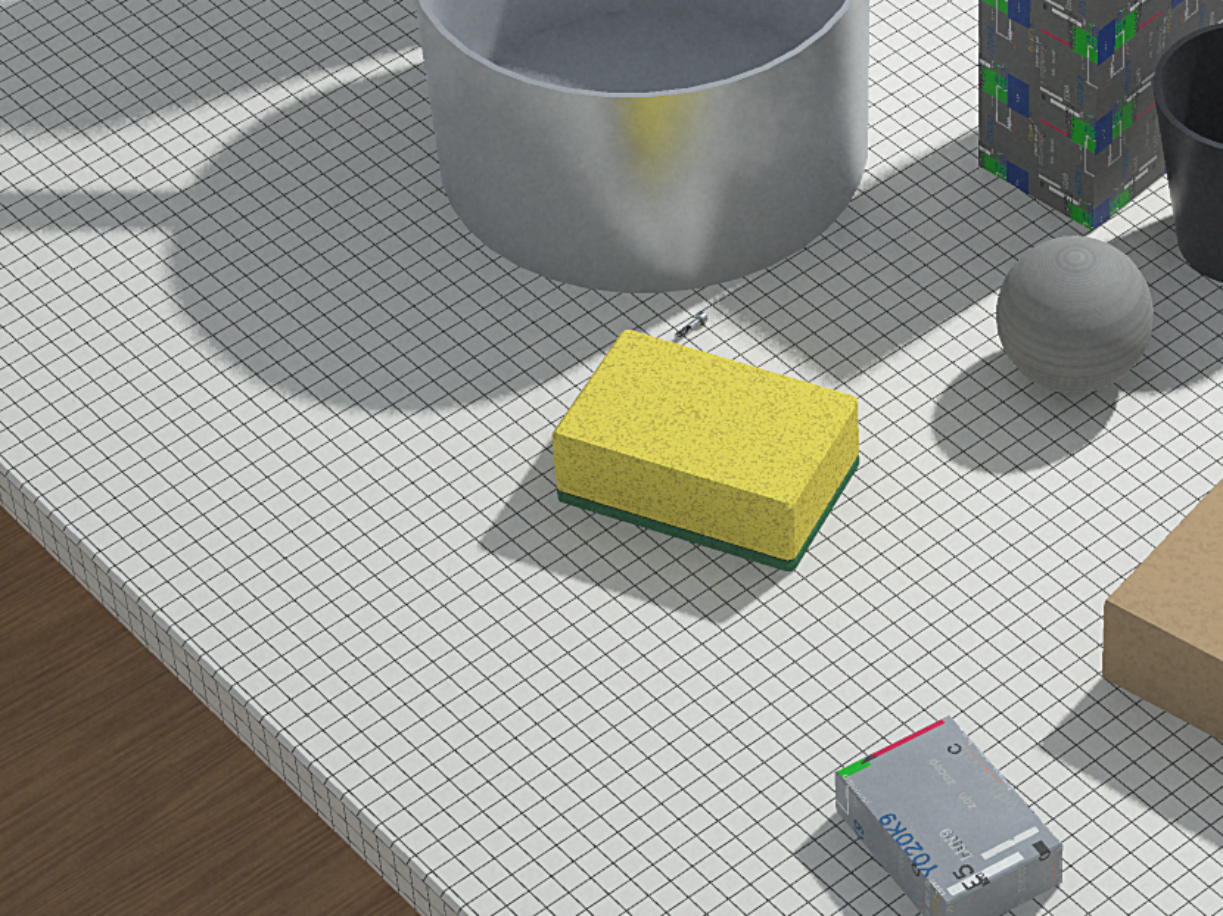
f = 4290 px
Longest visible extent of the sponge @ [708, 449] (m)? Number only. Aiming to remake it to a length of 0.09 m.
0.12
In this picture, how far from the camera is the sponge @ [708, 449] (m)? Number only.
1.75
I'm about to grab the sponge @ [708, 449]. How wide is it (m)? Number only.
0.08
